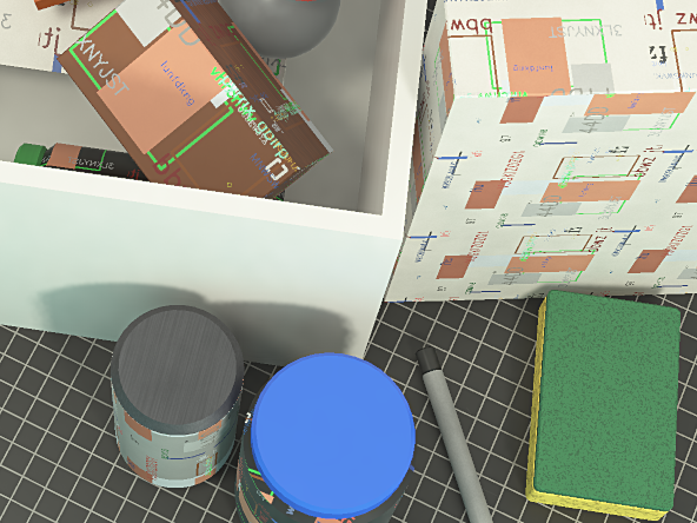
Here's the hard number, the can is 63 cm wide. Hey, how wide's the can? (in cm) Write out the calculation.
63 cm can't be right, so I'll go by the picture.
Depth ≈ 90.3 cm
Edges: (112, 396), (240, 396)
Apparent size = 240 - 112 = 128 px
Focal length ≈ 1850 px
True size = depth · apparent size / focal length = 90.3 · 128 / 1850 = 6.2 cm
